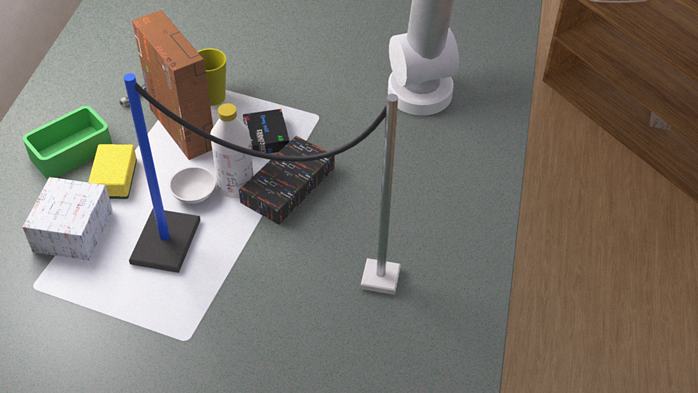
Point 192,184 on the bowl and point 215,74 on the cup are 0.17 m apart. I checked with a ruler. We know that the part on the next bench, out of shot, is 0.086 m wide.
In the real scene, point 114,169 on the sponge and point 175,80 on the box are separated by 0.15 m, point to point.
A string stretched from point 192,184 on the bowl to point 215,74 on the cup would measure 0.17 m.
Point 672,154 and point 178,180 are 1.39 m apart.
